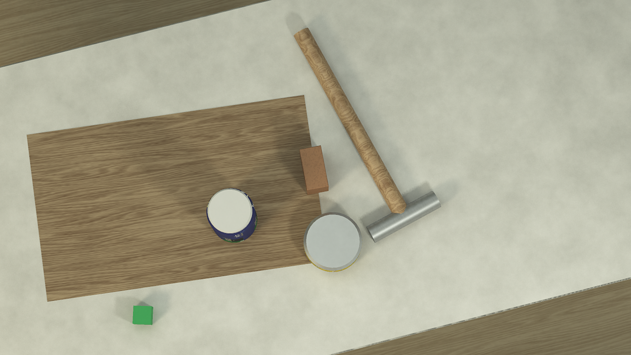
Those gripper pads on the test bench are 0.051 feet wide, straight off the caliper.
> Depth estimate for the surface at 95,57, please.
Roughly 8 feet
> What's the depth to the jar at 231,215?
Roughly 7.4 feet
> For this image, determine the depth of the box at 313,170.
Roughly 7.7 feet
